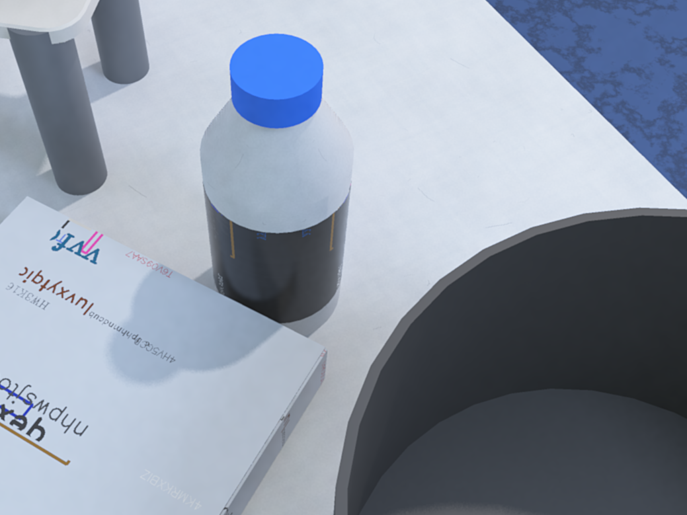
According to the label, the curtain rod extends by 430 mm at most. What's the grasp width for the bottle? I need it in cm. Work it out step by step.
Distance ≈ 30.8 cm
Edges: (202, 176), (350, 190)
Apparent size = √((350 - 202)² + (190 - 176)²) = 149 px
Focal length ≈ 880 px
Real size = distance × apparent size / focal length = 30.8 × 149 / 880 = 5.2 cm
